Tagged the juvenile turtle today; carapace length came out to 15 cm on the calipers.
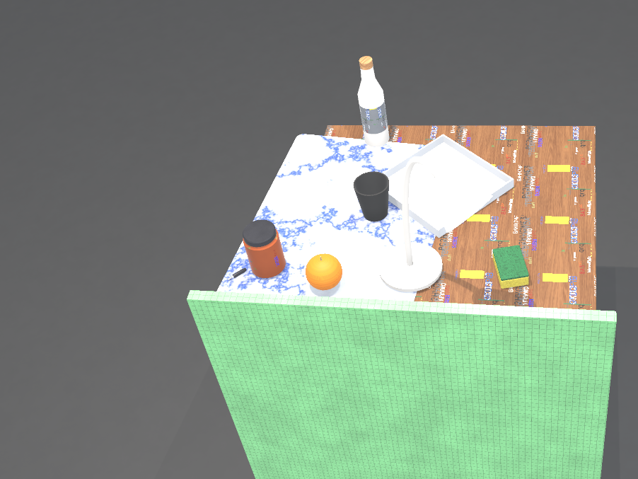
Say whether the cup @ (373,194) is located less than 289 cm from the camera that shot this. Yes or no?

yes

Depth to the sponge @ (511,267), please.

roughly 190 cm

